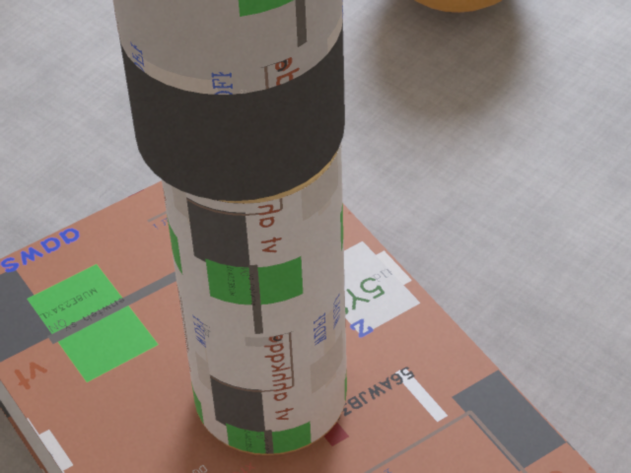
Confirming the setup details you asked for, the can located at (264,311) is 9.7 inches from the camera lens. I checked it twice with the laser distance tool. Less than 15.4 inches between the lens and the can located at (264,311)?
Yes.
